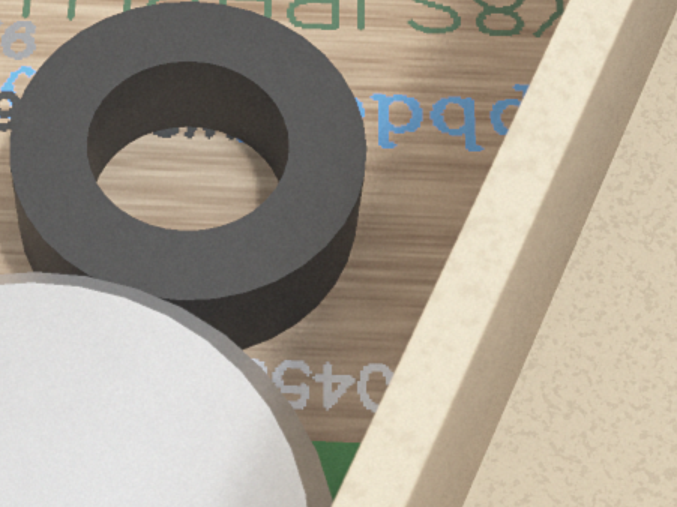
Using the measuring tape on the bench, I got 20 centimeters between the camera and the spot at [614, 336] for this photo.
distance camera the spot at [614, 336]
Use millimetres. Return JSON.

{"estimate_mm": 200}

